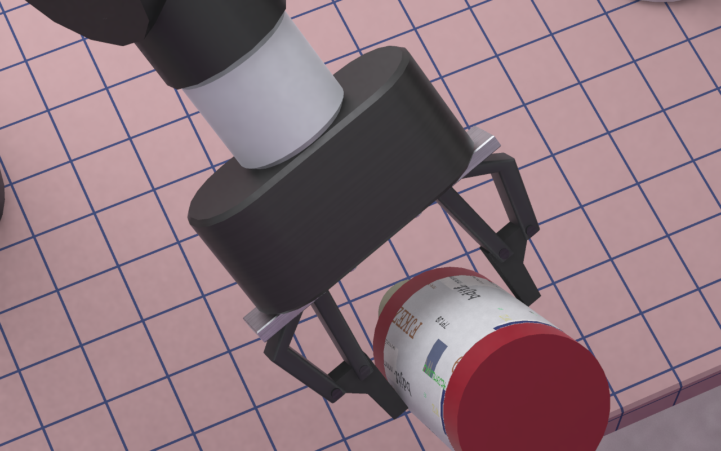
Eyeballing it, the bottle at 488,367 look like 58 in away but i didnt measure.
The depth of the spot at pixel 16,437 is 41.2 in.
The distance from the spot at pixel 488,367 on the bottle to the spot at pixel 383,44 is 14.4 in.
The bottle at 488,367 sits 32.3 in from the camera.
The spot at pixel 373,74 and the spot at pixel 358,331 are 10.1 in apart.
